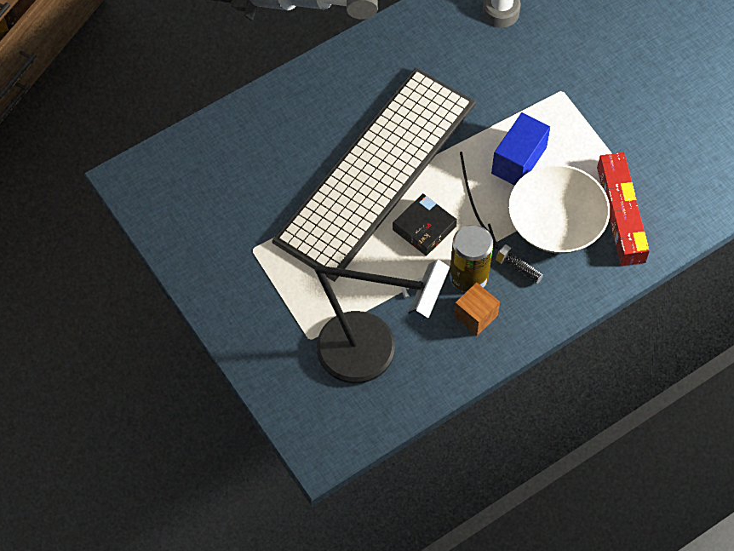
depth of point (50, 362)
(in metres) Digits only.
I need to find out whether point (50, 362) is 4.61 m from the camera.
3.35
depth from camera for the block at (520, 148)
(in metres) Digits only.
2.79
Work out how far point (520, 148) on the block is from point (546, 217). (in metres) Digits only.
0.13
